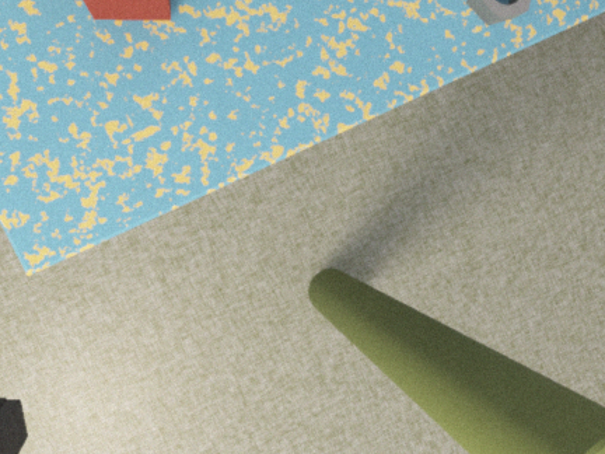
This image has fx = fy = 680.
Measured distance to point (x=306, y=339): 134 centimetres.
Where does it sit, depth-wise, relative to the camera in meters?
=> 1.34 meters
